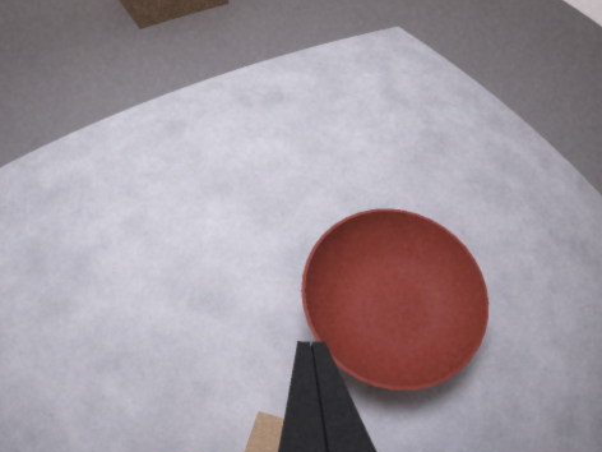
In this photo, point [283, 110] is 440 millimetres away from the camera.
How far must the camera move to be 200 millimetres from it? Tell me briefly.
That would be 240 millimetres.
